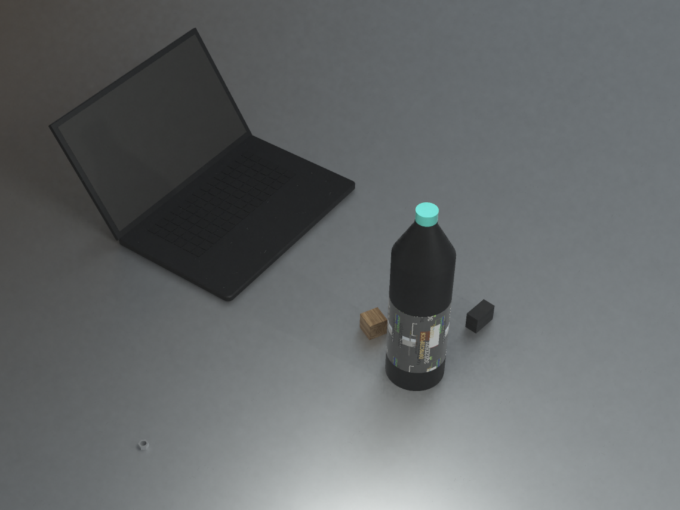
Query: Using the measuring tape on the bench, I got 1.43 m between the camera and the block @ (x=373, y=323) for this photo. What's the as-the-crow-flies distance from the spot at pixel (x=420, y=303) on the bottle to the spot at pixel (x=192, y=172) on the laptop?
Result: ~0.49 m.
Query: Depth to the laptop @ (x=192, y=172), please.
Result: ~1.65 m.
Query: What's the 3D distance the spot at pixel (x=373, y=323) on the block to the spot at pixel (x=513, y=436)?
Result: ~0.22 m.
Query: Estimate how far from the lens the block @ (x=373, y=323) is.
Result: 1.43 m.
